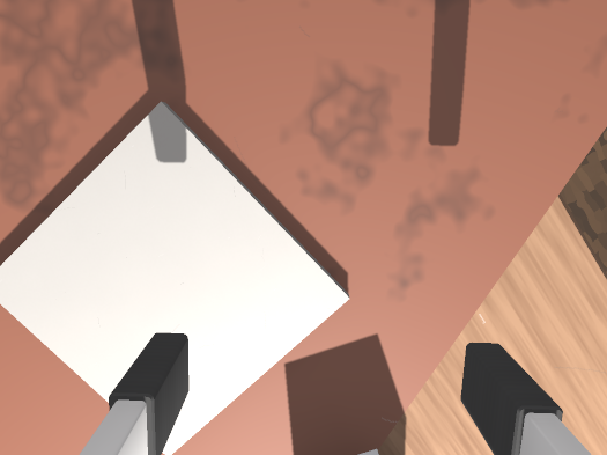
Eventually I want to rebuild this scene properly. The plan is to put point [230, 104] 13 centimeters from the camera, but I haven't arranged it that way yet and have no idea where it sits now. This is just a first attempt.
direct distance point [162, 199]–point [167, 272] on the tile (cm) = 2.9
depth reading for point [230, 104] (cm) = 17.4
